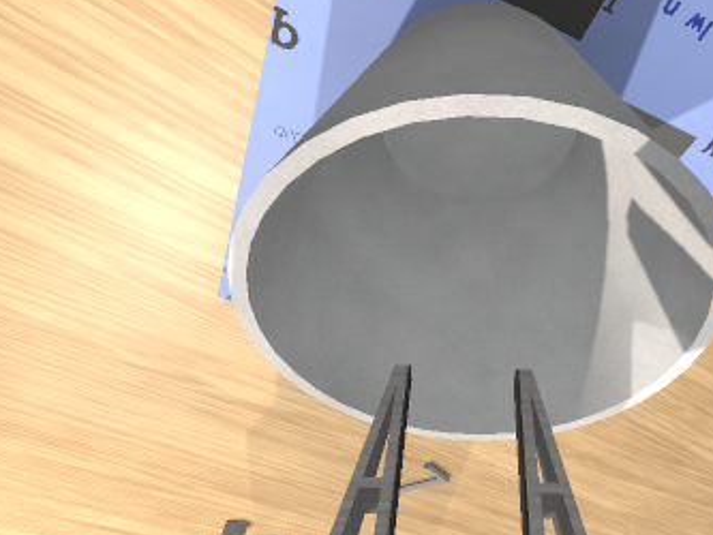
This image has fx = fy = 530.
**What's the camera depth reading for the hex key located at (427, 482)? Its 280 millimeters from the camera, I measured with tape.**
280 millimeters

